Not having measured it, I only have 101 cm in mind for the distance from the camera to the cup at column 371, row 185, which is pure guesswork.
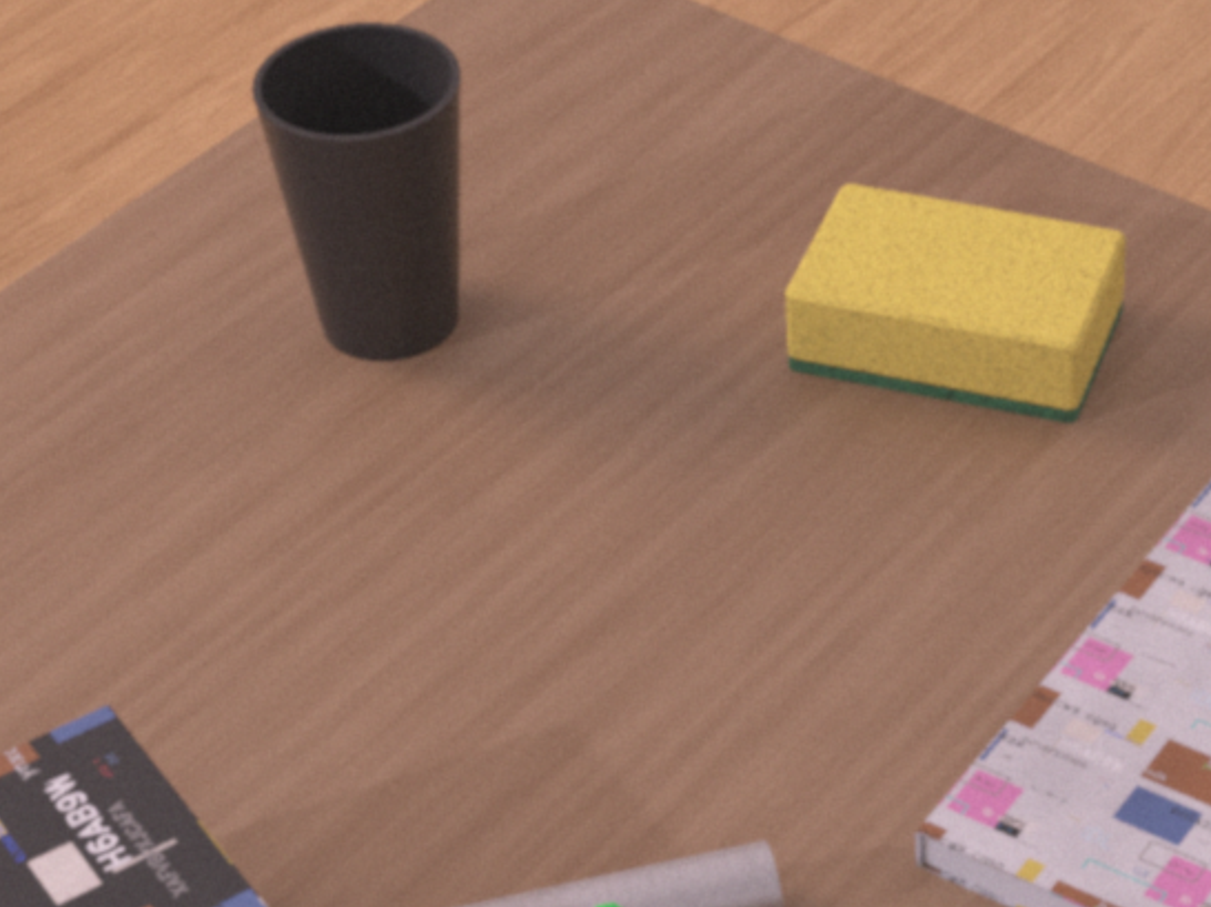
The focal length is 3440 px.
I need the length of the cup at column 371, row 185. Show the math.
Distance from the camera ≈ 130.0 cm
Edges: (357, 23), (357, 358)
Span in pixels = 358 − 23 = 335 px
Actual span = distance from the camera × span in pixels ÷ focal length = 130.0 × 335 ÷ 3440 = 12.7 cm
